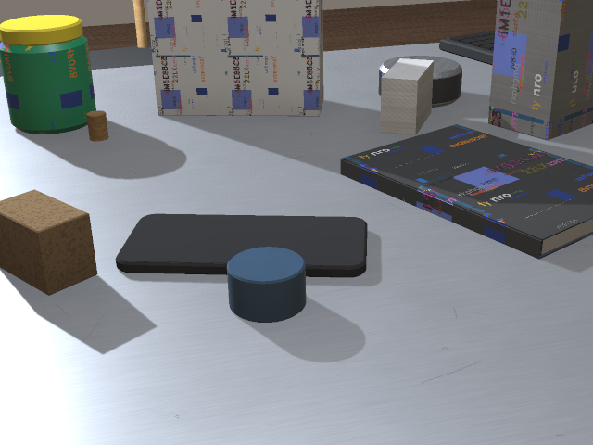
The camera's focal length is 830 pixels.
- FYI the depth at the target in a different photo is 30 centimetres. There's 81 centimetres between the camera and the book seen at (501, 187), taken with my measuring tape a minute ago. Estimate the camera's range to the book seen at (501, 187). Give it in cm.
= 81
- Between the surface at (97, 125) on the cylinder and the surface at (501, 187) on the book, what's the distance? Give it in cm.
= 49.5
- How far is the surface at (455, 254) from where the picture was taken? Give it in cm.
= 72.3
